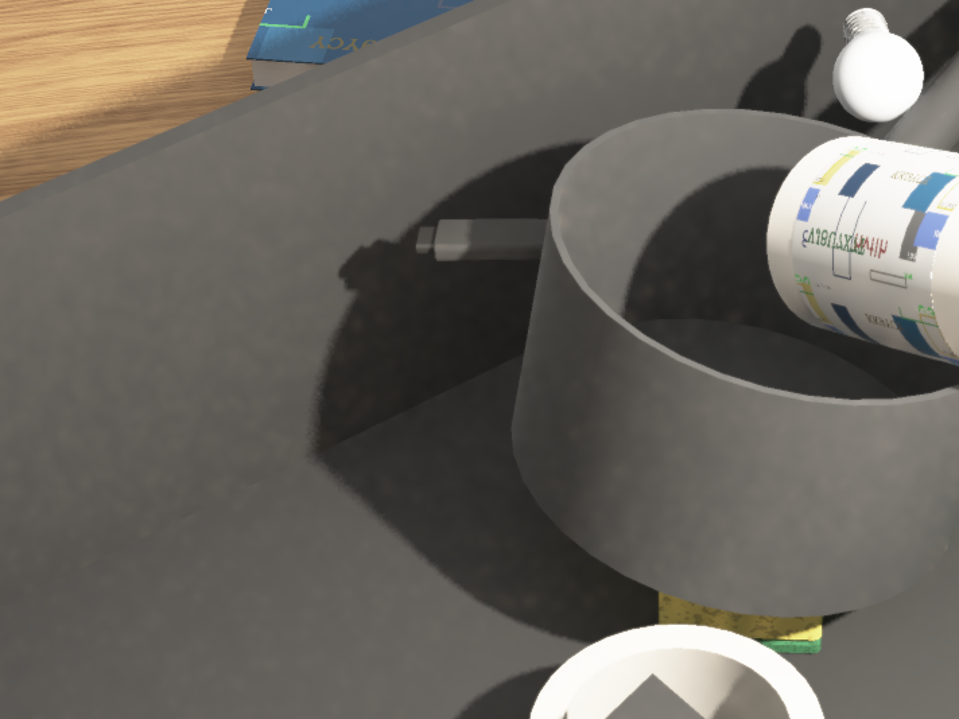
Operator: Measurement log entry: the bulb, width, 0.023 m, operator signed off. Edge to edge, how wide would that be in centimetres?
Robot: 2.3
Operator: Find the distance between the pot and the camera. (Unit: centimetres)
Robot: 66.6
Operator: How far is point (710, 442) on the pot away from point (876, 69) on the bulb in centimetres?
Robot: 14.3
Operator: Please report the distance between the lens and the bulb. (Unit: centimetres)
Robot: 75.3
